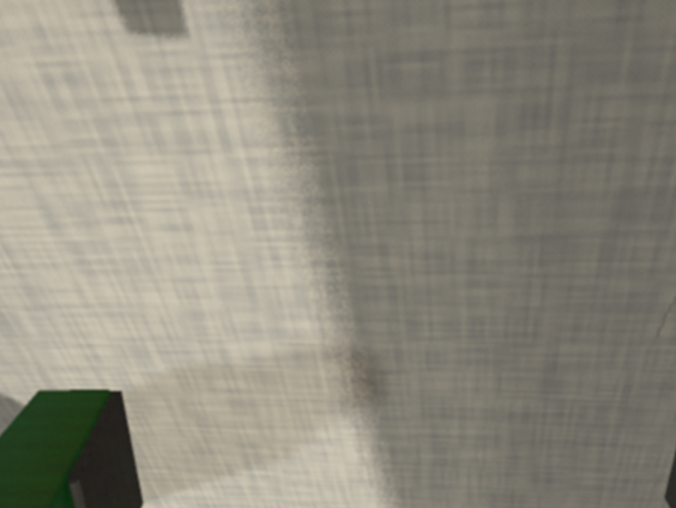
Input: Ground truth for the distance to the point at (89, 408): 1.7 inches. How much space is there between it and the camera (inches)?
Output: From what you told me, 1.7 inches.
